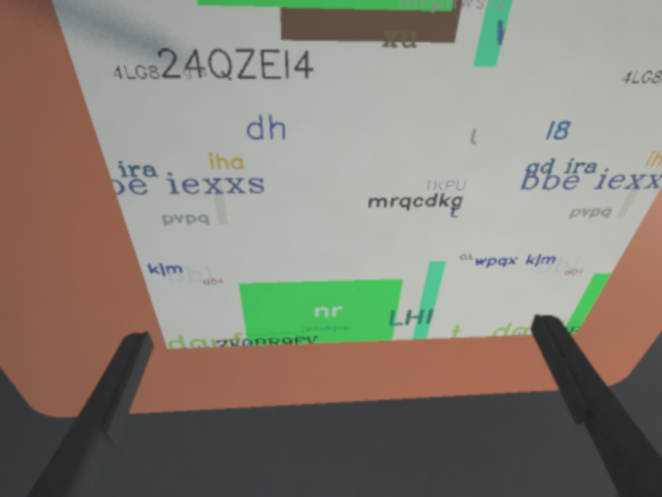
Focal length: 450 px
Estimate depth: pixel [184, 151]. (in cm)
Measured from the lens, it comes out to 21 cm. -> It's 21 cm away.
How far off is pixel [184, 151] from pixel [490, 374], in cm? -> Straight line: 27.5 cm.
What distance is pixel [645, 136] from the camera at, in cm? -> Depth: 22 cm.
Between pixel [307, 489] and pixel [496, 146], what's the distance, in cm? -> 39.5 cm
